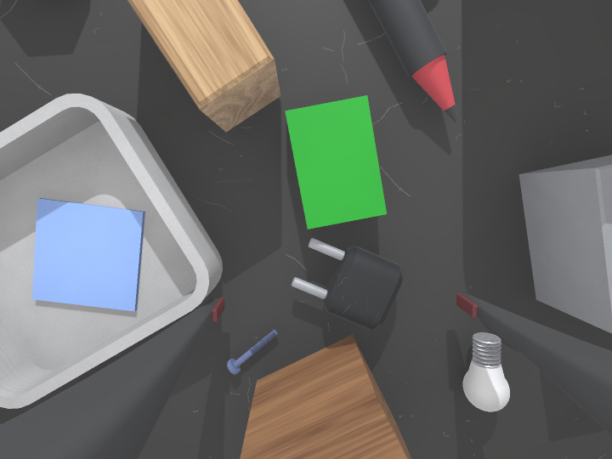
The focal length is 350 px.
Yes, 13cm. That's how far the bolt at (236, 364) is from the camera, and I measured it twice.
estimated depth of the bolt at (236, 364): 13cm
